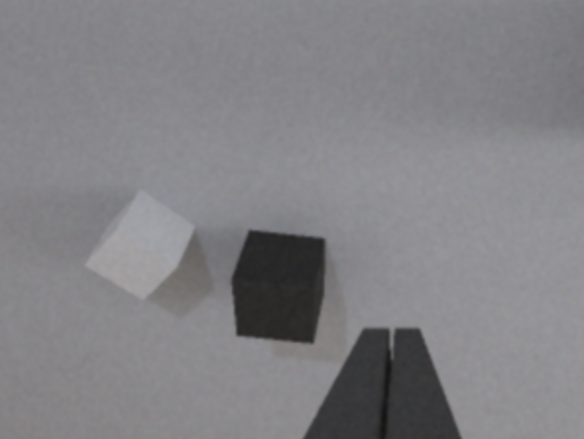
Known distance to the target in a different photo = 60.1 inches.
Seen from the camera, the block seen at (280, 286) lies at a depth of 11.9 inches.
